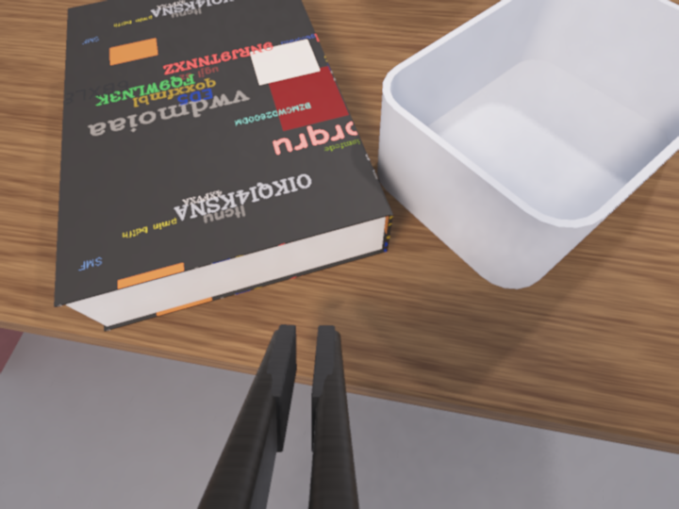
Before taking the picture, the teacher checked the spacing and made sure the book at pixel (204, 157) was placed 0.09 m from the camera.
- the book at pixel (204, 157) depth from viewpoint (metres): 0.09
